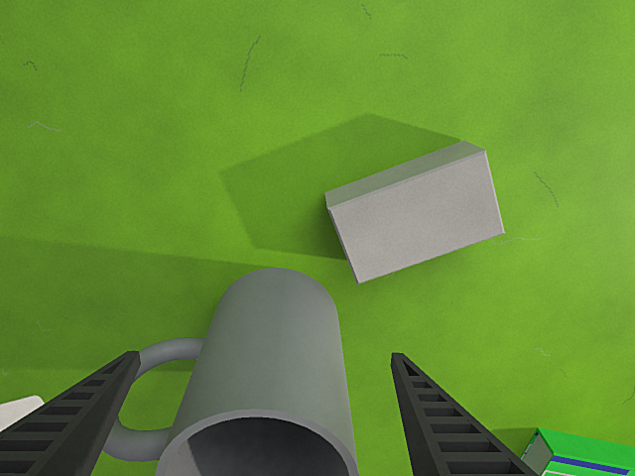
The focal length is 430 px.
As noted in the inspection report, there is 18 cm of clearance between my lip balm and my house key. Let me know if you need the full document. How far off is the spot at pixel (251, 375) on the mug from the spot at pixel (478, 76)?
~15.3 cm
